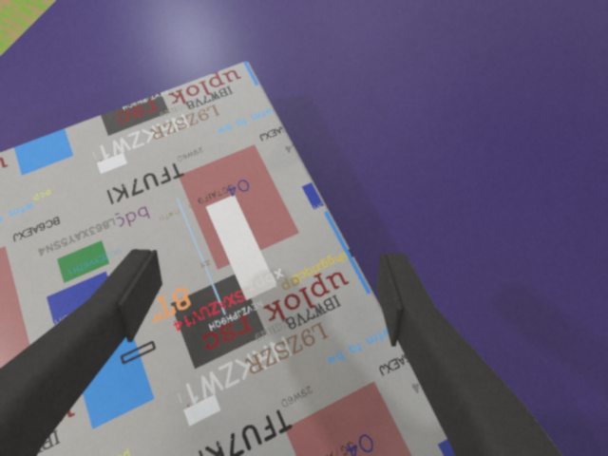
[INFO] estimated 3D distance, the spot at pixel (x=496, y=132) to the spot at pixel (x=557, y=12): 99 mm
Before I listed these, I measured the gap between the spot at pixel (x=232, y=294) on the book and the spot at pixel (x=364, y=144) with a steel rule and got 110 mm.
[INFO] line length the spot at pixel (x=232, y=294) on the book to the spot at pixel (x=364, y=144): 110 mm
